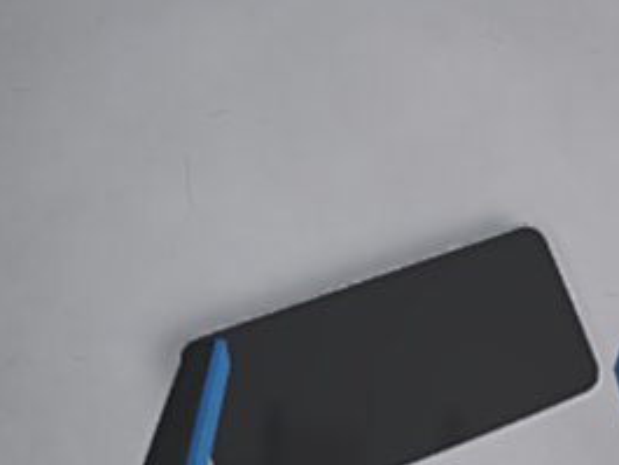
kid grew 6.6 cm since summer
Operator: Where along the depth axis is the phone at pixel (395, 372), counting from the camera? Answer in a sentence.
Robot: I'd say 22.1 cm.
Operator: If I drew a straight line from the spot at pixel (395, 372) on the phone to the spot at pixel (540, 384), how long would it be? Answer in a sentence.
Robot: The distance is about 5.1 cm.
